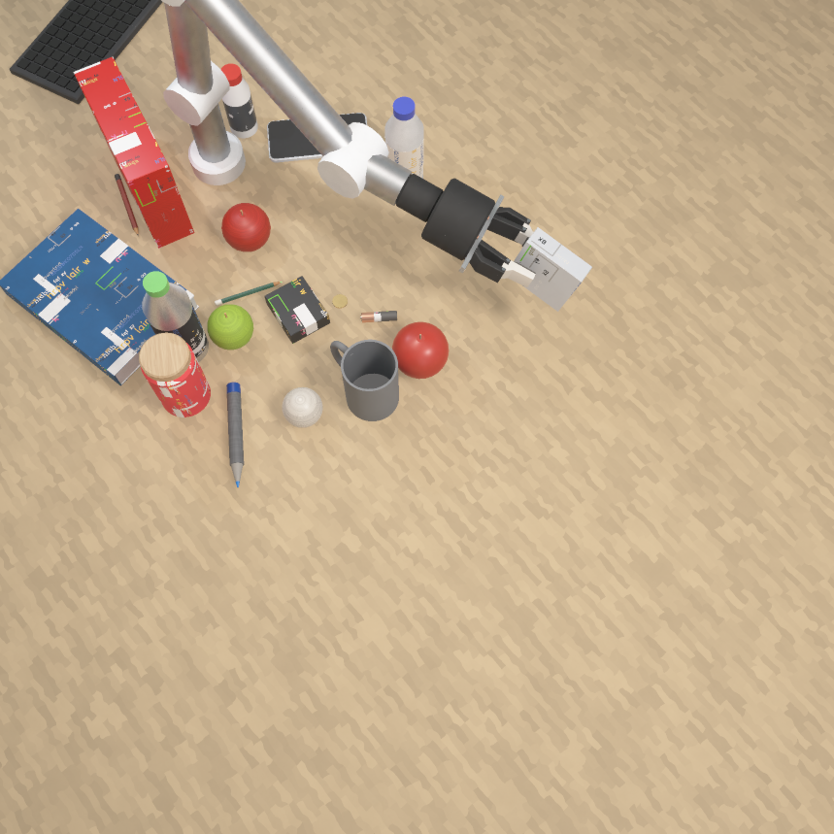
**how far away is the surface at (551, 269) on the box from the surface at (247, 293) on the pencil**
45.3 cm

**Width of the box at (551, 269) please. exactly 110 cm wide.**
Roughly 8.2 cm. The 110 cm figure must have the wrong number or unit.

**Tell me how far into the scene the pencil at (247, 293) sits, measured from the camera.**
136.3 cm

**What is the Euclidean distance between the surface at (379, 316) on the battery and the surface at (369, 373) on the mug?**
8.5 cm

